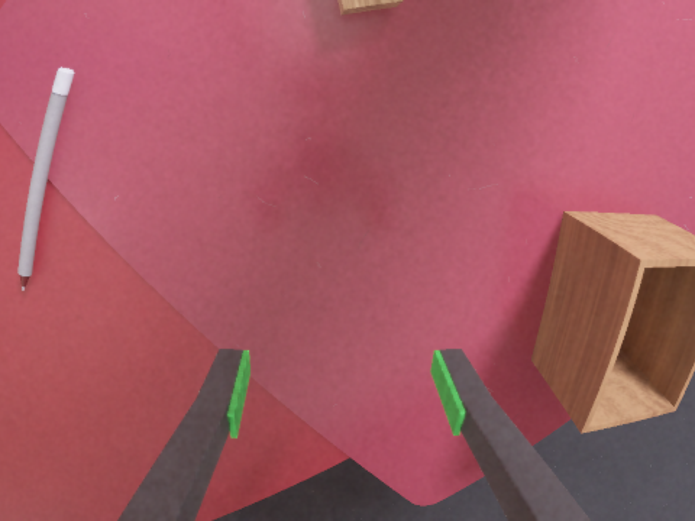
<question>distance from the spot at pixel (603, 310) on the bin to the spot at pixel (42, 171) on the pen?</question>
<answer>Approx. 11 inches</answer>
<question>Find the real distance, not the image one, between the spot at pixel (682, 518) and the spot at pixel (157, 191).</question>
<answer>Approx. 20.5 inches</answer>
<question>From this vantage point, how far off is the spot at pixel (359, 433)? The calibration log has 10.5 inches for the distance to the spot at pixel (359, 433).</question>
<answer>10.5 inches</answer>
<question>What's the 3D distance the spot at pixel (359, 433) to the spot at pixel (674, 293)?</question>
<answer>Approx. 8.3 inches</answer>
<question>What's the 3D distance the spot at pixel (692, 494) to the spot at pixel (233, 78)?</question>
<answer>Approx. 20.5 inches</answer>
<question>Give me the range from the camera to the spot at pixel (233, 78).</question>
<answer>Approx. 7.1 inches</answer>
